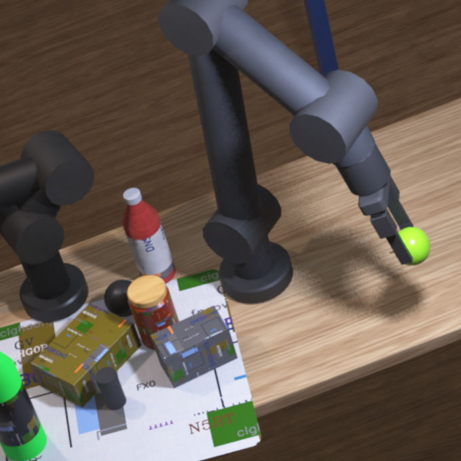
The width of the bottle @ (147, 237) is 0.06 m.
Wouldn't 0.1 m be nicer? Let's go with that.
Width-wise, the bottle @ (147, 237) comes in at 0.06 m.
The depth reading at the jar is 2.99 m.
